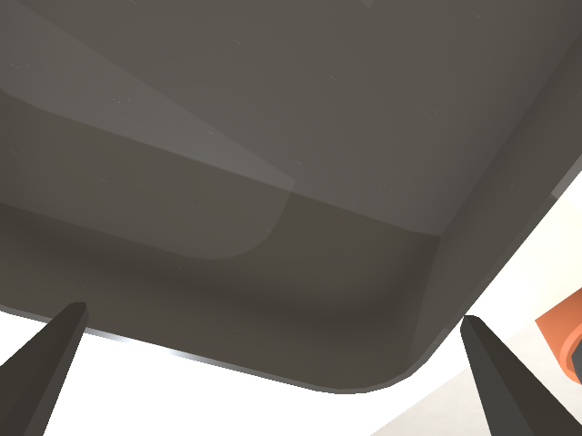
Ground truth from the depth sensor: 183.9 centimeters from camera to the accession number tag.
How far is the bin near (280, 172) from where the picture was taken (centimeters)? 26.5
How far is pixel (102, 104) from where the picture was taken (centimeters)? 24.5
